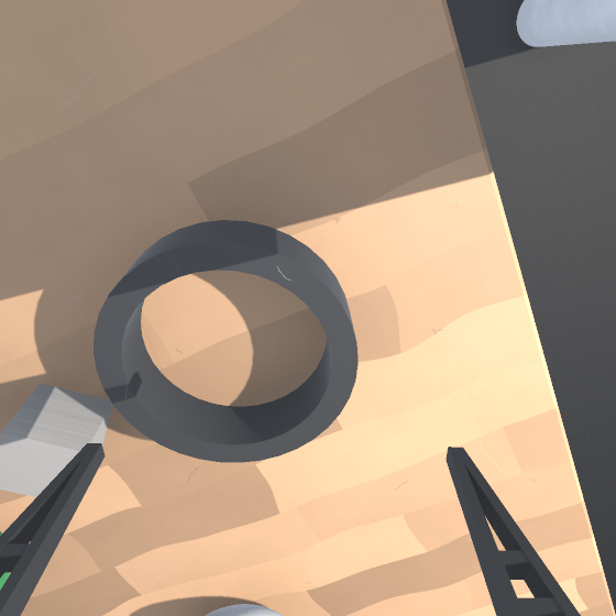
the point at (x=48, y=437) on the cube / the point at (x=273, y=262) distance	4.4 inches
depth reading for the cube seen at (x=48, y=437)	7.1 inches
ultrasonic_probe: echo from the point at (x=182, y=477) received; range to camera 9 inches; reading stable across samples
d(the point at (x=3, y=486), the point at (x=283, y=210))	6.1 inches
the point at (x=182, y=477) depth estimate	9 inches
